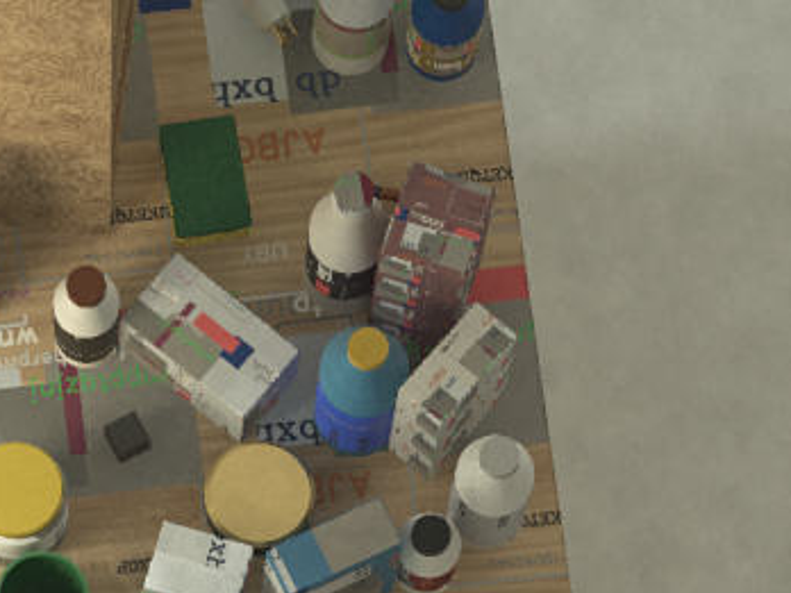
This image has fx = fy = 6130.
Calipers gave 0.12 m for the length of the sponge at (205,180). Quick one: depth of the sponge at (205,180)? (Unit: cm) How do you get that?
Actual span ≈ 12.0 cm (your figure)
Endpoints: (195, 122), (215, 240)
Apparent span = sqrt((215 - 195)^2 + (240 - 122)^2) = 120 px
Distance from the camera = focal length * actual span / apparent span = 6130 * 12.0 / 120 = 613.0 cm
